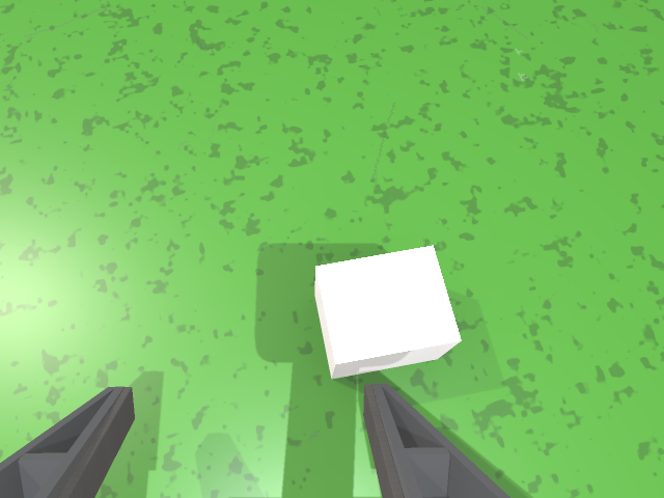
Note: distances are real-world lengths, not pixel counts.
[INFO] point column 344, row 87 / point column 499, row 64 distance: 5.4 cm.
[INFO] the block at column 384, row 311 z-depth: 12.4 cm.
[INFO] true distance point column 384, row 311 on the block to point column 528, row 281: 5.4 cm.
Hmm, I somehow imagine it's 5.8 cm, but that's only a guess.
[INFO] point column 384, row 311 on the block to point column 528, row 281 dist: 5.4 cm.
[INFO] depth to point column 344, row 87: 17.7 cm.
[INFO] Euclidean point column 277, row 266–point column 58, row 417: 7.1 cm.
